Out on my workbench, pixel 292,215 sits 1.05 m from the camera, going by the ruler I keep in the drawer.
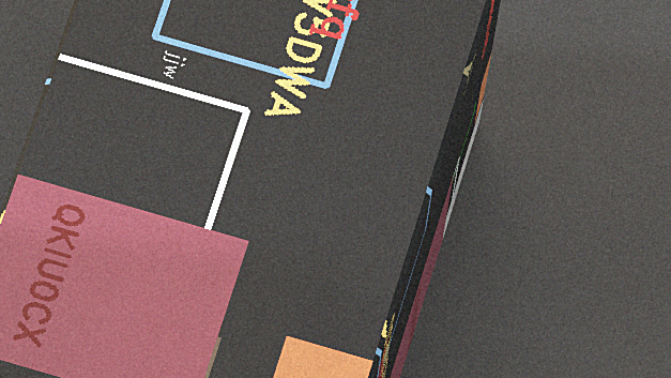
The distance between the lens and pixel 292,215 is 1.05 m.
